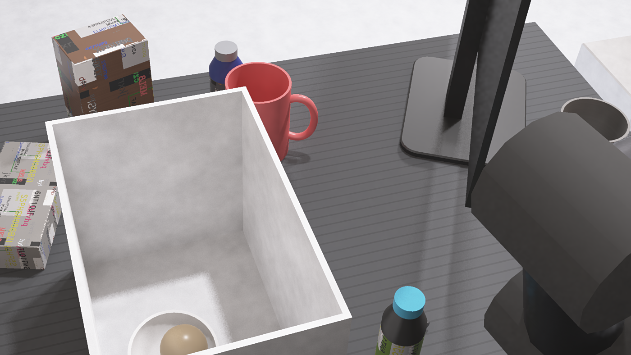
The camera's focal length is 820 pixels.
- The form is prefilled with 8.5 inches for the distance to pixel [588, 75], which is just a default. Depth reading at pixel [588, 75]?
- about 92.7 inches
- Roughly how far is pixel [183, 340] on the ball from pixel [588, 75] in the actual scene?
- about 73.7 inches
